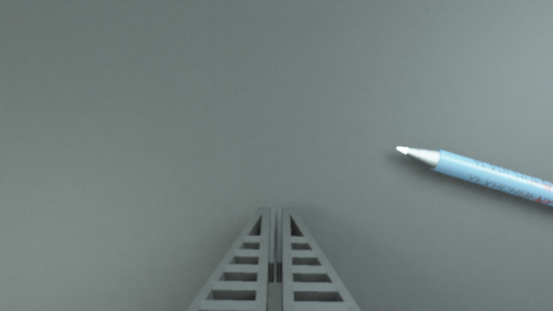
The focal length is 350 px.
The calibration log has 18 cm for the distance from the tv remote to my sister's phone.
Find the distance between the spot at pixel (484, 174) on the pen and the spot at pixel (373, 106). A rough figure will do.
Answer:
5 cm
